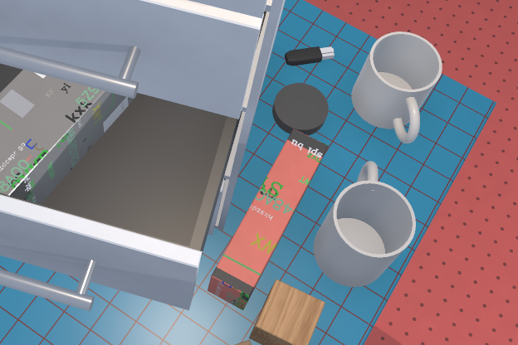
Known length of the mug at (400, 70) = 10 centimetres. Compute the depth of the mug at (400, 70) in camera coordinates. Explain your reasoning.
Actual span: about 10.0 cm (from the question)
Edges: (378, 126), (419, 36)
Span in pixels = sqrt((419 - 378)^2 + (126 - 36)^2) = 99 px
Focal length: about 750 px
Distance = focal length * actual span / span in pixels = 750 * 10.0 / 99 = 75.8 cm
